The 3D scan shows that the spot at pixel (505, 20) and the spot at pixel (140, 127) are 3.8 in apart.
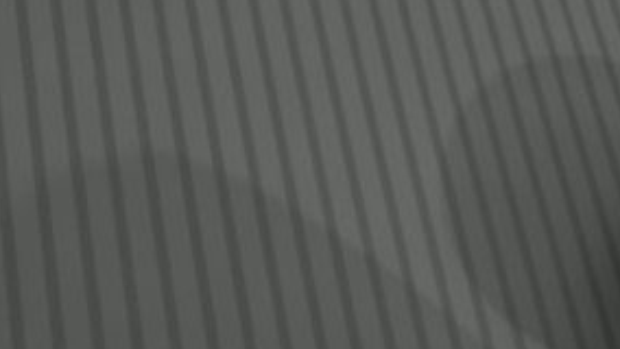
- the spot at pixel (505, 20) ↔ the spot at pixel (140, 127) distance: 3.8 in
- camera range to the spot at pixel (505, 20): 9.2 in
